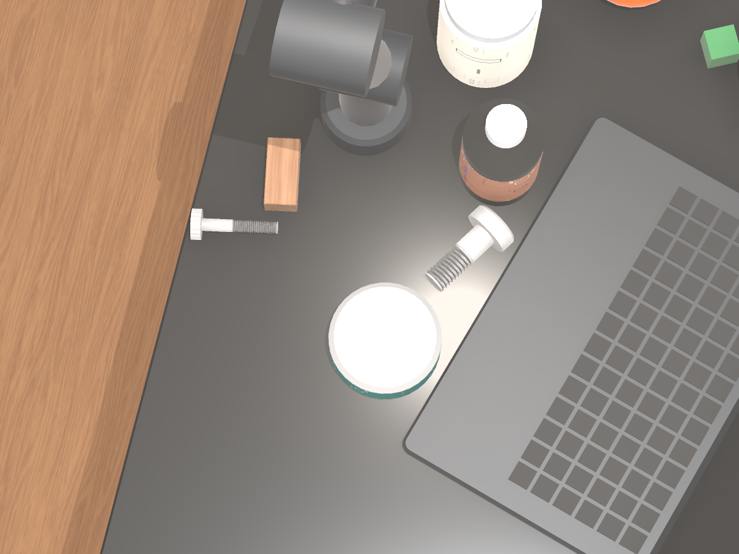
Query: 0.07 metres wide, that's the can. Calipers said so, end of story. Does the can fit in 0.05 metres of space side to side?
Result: Nope
